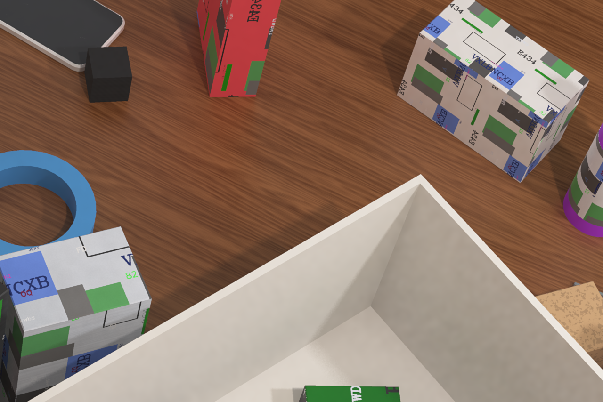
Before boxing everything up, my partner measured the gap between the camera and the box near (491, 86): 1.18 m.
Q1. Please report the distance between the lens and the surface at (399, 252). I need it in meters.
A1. 1.09 m

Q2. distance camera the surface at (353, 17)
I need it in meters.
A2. 1.28 m

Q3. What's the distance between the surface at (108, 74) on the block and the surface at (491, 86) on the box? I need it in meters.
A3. 0.24 m

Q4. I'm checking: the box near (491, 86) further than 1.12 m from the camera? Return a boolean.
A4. true

